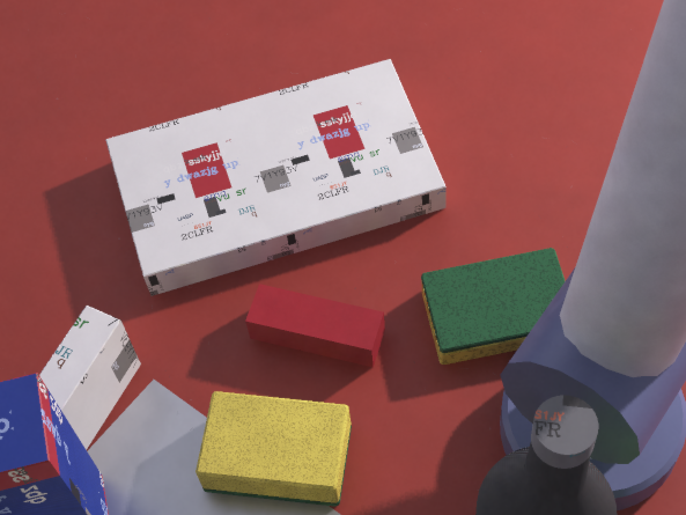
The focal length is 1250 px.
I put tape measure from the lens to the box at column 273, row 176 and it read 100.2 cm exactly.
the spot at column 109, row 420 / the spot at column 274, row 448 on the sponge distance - 14 cm
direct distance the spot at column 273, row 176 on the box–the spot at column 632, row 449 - 38.2 cm
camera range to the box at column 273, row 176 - 100.2 cm
